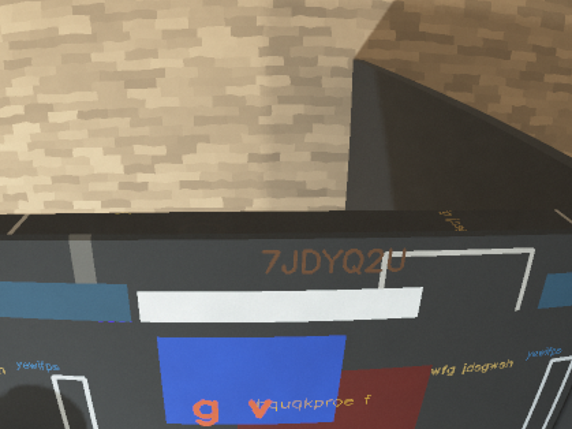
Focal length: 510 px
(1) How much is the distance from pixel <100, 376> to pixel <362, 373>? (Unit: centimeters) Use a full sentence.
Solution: Measured in 3D, the distance from pixel <100, 376> to pixel <362, 373> is 13.9 centimetres.
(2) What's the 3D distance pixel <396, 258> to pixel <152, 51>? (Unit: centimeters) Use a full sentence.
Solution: Taking depth into account, pixel <396, 258> and pixel <152, 51> are 79.8 centimetres apart.
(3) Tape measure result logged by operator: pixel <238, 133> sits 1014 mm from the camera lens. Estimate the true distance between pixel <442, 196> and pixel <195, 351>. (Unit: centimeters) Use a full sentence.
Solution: Measured in 3D, the distance from pixel <442, 196> to pixel <195, 351> is 39.5 centimetres.
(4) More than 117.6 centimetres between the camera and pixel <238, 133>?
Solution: Nope
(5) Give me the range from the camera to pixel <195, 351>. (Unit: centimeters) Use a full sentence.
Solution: The depth of pixel <195, 351> is 25.6 centimetres.
